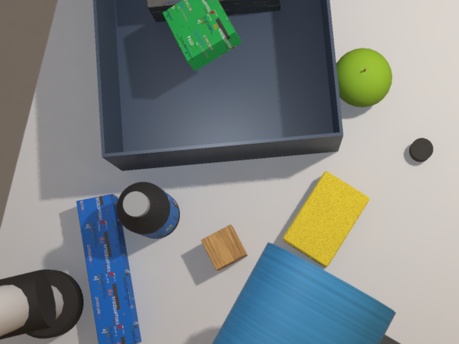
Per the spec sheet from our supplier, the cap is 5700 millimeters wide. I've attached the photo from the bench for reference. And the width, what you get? Roughly 28 millimeters. The 5700 millimeters figure must have the wrong number or unit.
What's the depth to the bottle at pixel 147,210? ~973 millimeters.
